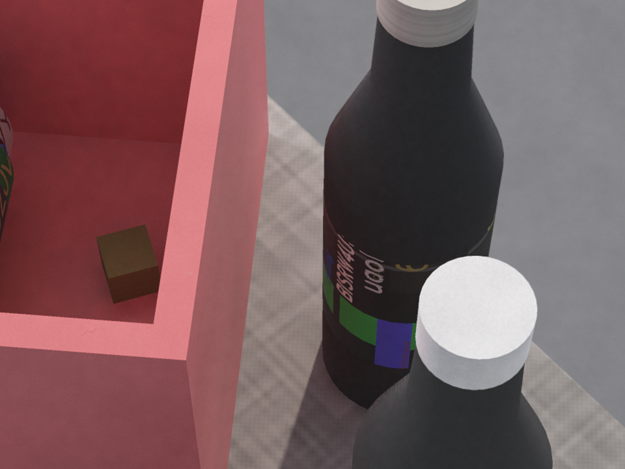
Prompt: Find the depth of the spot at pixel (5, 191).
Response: 26.5 inches

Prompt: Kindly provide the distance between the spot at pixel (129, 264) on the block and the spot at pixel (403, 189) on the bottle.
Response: 6.8 inches

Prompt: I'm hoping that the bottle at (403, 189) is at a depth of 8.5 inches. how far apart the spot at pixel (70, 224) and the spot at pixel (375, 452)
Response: 10.2 inches

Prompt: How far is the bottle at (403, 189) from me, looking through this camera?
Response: 21.6 inches

